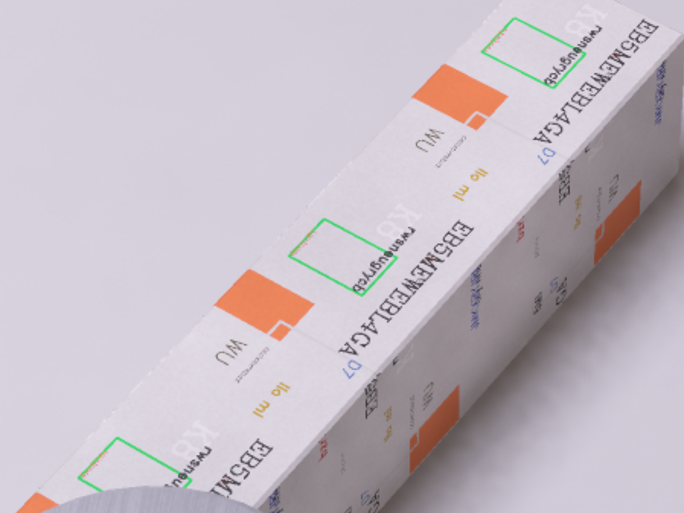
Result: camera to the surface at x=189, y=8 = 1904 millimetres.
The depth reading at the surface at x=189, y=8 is 1904 millimetres.
